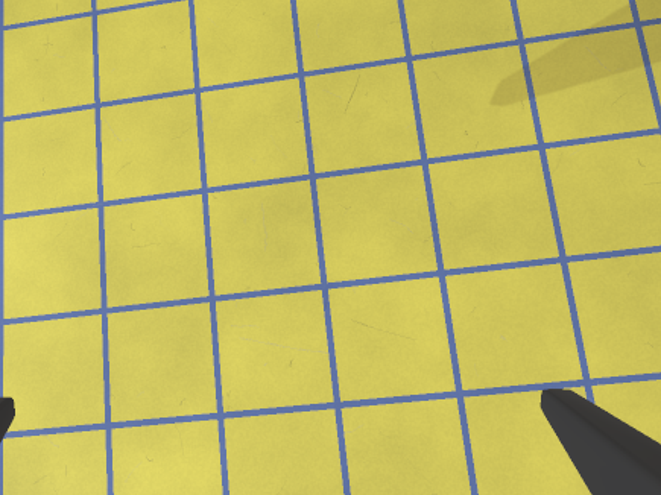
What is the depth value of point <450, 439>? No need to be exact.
20 cm
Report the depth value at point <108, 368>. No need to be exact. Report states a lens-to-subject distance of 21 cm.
21 cm
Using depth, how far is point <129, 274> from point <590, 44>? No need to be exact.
17 cm
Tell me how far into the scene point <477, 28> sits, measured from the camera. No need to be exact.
22 cm
